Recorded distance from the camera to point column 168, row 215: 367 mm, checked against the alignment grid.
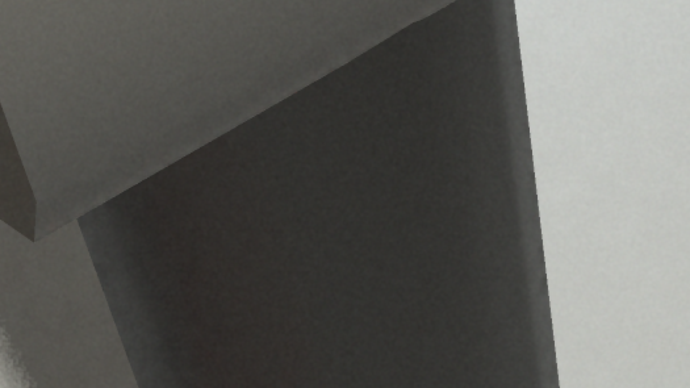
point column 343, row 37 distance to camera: 322 mm
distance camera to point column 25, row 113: 290 mm
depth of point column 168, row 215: 367 mm
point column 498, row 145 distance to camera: 384 mm
